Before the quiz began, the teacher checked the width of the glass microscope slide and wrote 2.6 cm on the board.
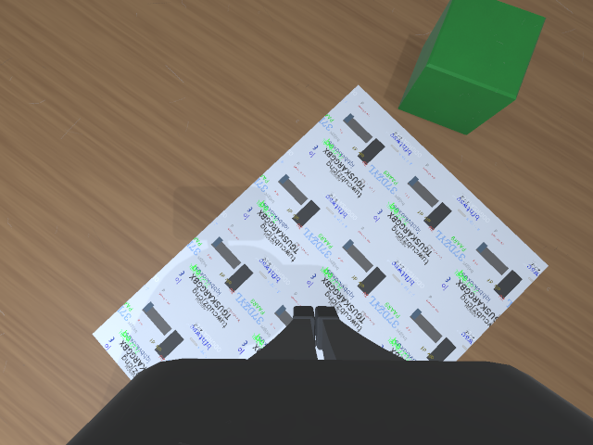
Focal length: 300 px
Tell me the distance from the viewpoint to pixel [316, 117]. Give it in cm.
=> 25 cm
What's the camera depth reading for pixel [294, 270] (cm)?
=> 23.7 cm
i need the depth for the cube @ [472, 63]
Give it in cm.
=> 18.9 cm
